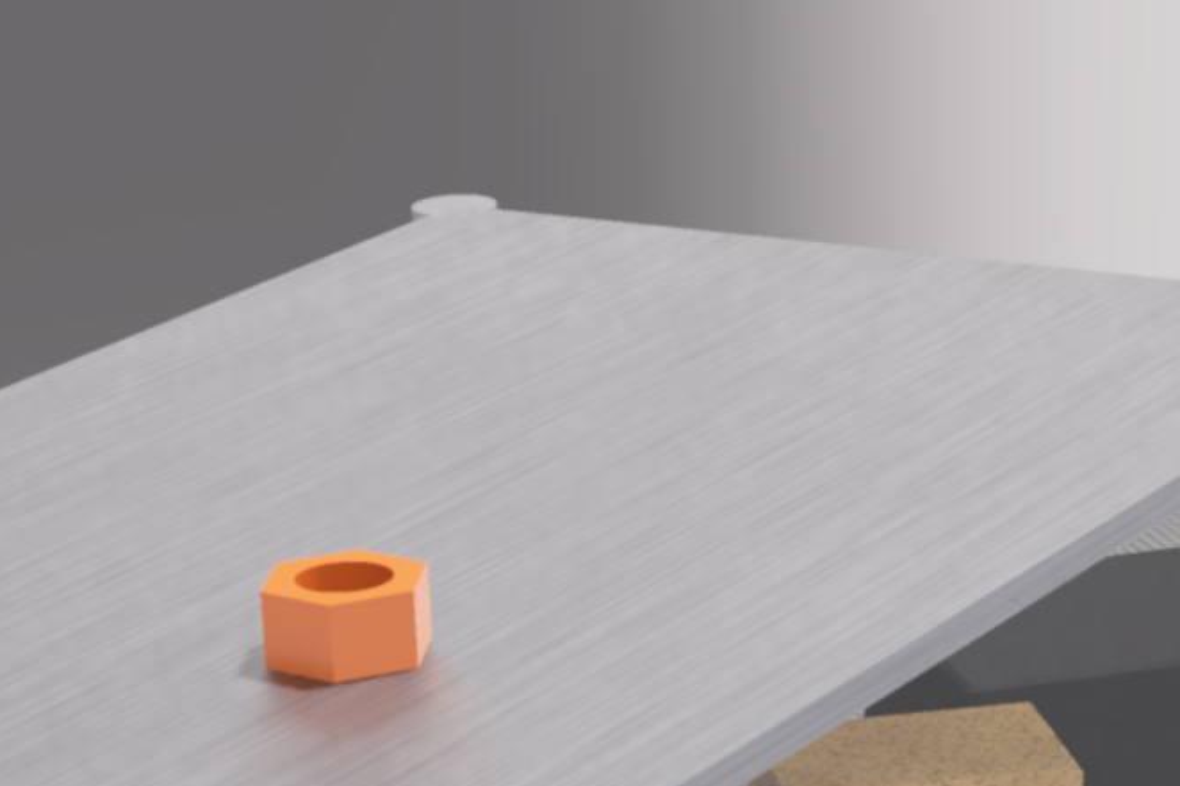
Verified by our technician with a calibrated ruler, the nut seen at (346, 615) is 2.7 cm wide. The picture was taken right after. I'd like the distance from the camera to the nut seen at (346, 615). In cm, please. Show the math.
Real size = 2.7 cm (from the question)
Opposite edges: (262, 622), (427, 610)
Size in pixels = √((427 − 262)² + (622 − 610)²) = 165 px
Focal length ≈ 4650 px
Distance = focal length × real size / size in pixels = 4650 × 2.7 / 165 = 76.1 cm
